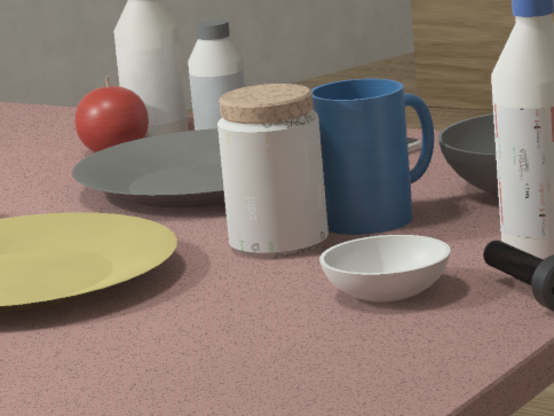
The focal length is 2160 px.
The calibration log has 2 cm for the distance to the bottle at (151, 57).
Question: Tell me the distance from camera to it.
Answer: About 2 m, going by the photo. Is 2 cm a typo?

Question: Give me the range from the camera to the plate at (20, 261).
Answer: 1.67 m

